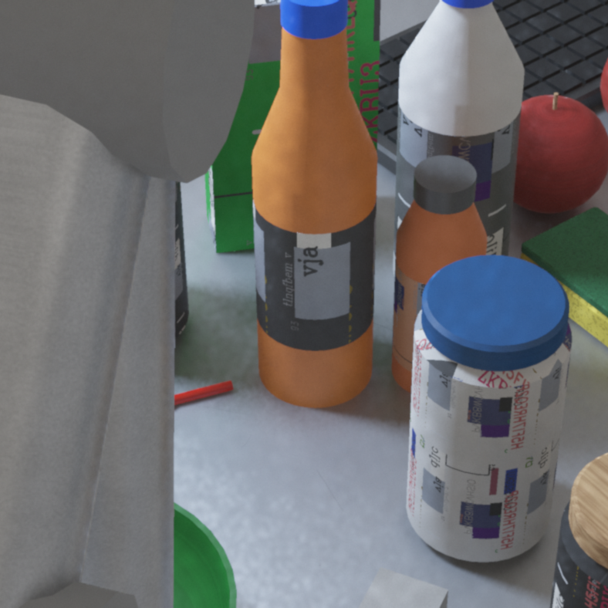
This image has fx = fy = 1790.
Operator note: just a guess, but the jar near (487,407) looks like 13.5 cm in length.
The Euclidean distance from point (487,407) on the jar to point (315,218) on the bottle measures 13.3 cm.
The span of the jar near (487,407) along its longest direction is 14.7 cm.
